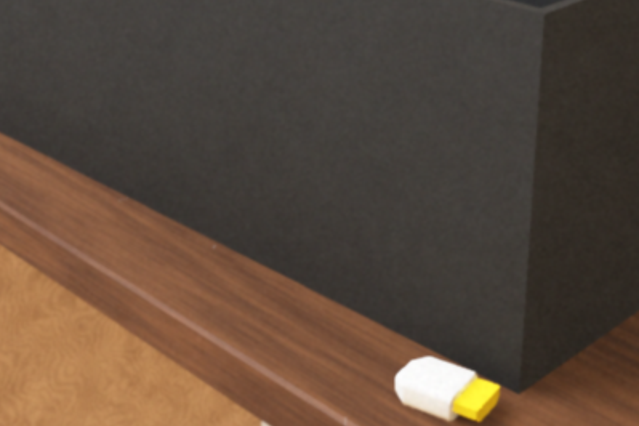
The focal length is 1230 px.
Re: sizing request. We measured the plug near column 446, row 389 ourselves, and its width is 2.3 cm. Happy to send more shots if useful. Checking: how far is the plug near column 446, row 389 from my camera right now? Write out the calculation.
Real size ≈ 2.3 cm (given)
Endpoints: (437, 416), (455, 366)
Size in the image = √((455 - 437)² + (416 - 366)²) = 53 px
Distance = focal length · real size / size in the image = 1230 · 2.3 / 53 = 53.4 cm
